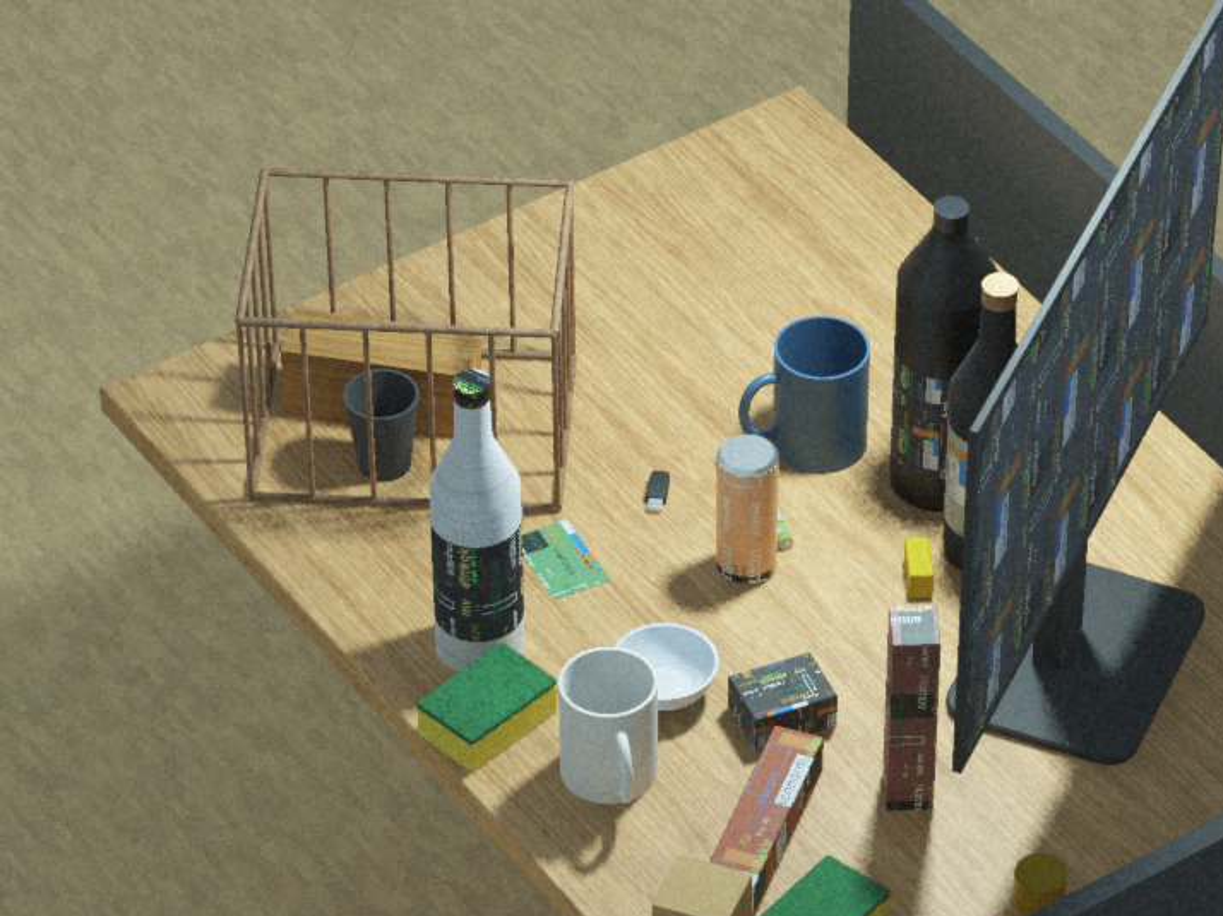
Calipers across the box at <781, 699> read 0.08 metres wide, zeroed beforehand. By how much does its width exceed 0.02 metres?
0.06 metres.
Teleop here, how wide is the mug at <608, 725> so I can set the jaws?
0.08 metres.
